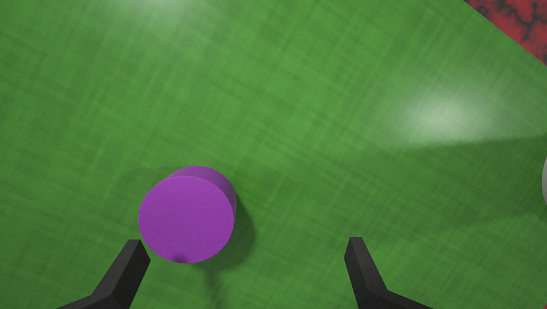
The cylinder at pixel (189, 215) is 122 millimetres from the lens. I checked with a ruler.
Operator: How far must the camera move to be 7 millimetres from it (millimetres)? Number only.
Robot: 115
